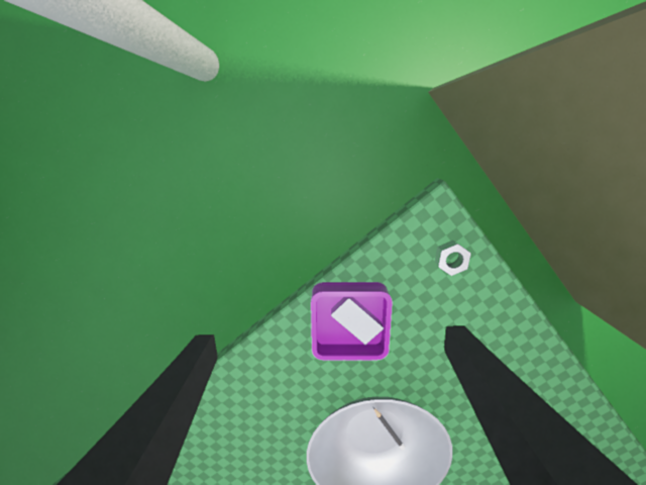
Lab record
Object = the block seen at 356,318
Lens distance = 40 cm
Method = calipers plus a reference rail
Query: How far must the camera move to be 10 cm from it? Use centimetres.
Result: 30 cm
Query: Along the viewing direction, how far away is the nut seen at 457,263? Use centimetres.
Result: 38.9 cm
